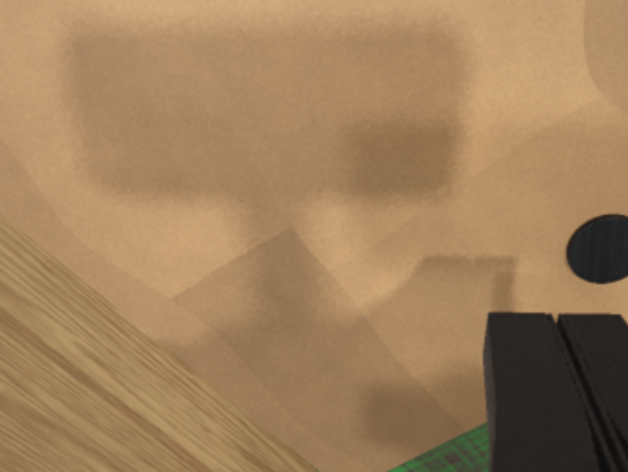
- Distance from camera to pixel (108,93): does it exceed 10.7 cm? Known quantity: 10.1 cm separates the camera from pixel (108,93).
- No.
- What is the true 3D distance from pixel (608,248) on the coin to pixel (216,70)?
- It comes to 8.3 cm.
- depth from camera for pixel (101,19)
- 9.4 cm.
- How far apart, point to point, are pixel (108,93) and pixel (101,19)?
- It comes to 1.3 cm.
